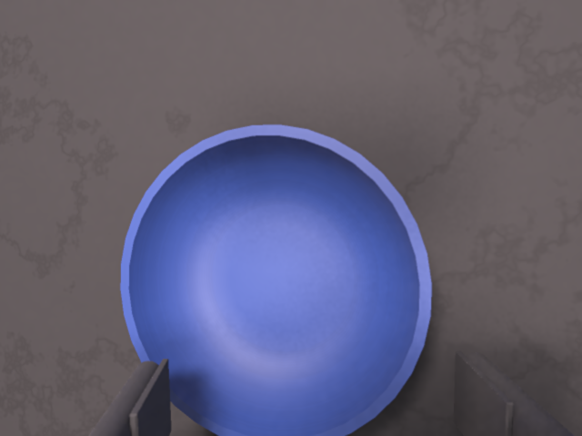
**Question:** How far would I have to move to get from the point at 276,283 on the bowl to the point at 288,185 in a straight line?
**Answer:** Approximately 1.3 in.

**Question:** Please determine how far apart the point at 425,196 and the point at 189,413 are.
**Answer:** Approximately 3.9 in.

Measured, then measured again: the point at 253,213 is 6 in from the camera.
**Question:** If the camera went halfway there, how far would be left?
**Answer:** 3 in.

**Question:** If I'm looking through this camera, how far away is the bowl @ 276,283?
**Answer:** Approximately 5.9 in.

